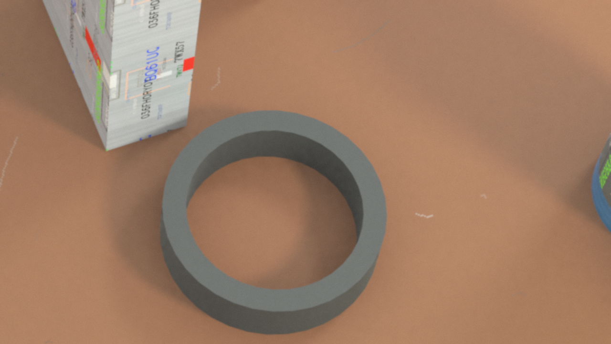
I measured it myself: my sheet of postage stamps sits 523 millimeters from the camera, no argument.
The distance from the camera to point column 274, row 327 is 949 millimeters.
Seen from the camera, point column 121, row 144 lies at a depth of 987 millimeters.
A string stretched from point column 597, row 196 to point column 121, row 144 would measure 212 millimeters.
